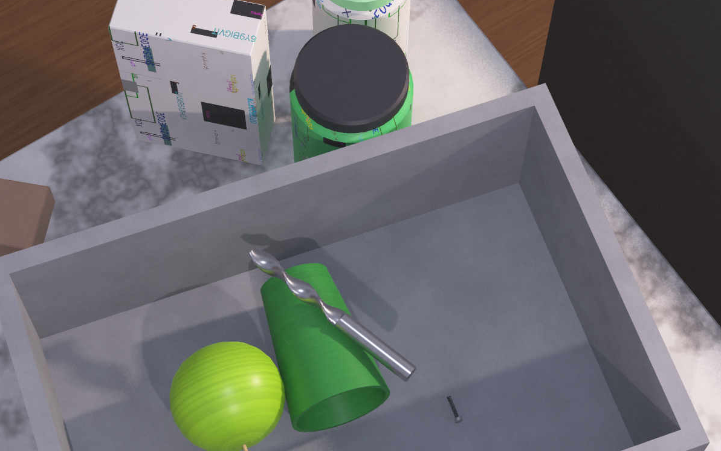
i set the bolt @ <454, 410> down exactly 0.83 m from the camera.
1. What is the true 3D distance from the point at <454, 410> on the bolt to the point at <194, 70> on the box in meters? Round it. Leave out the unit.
0.21
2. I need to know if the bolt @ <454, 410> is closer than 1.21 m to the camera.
Yes.
